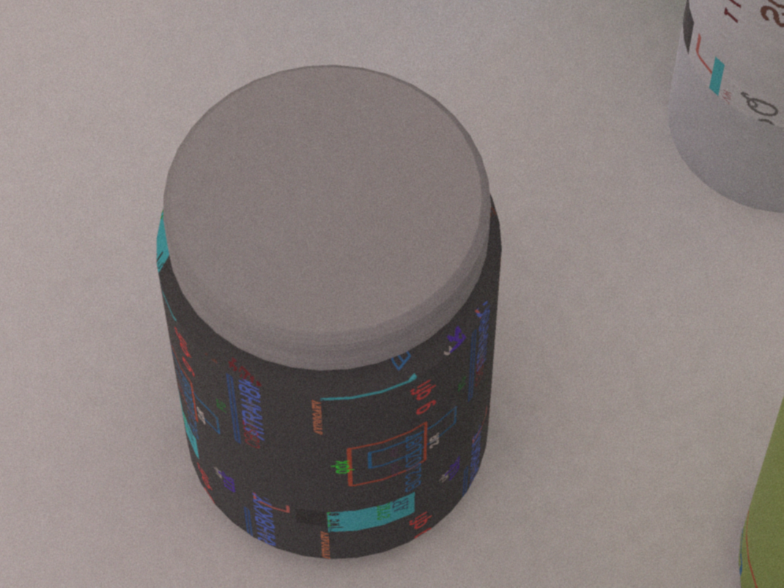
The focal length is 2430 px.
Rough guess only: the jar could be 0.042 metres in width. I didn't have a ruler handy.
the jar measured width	0.073 metres
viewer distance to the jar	0.497 metres
